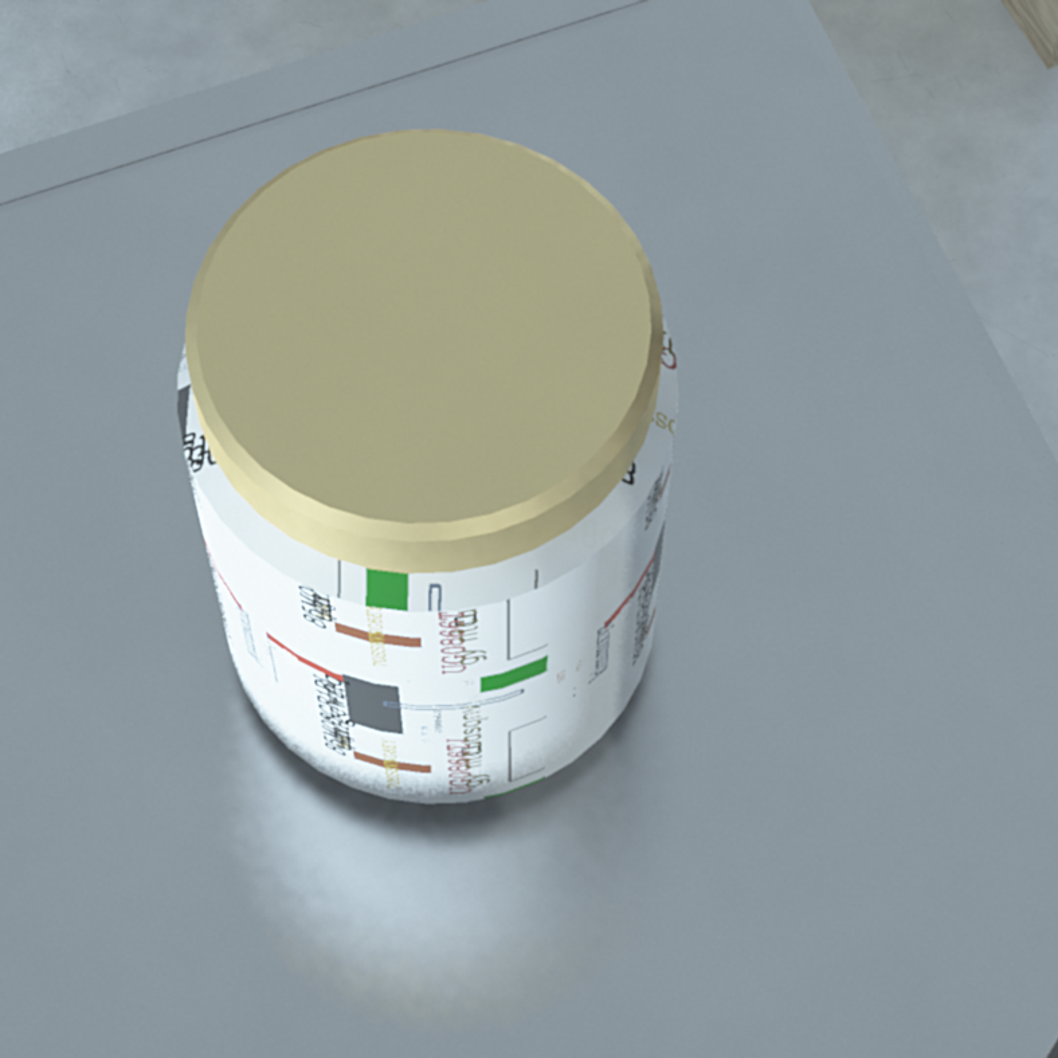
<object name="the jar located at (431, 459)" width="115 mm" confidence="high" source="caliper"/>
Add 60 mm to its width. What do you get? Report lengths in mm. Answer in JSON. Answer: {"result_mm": 175}
